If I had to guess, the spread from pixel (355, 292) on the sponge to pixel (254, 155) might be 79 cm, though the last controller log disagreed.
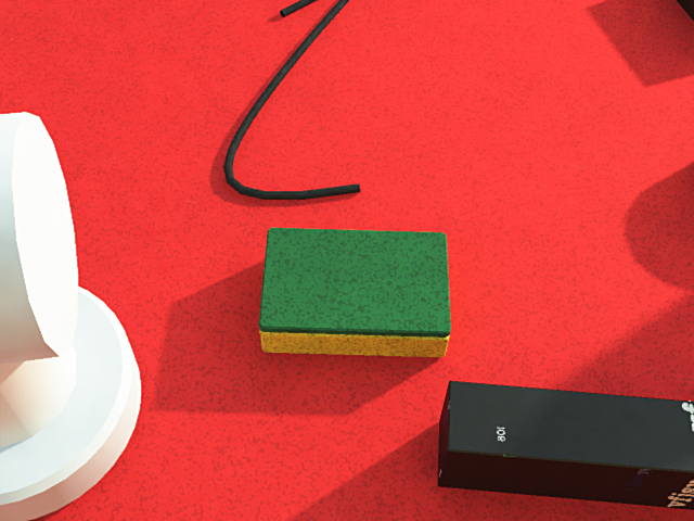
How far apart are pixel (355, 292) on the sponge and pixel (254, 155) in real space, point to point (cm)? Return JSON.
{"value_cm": 15}
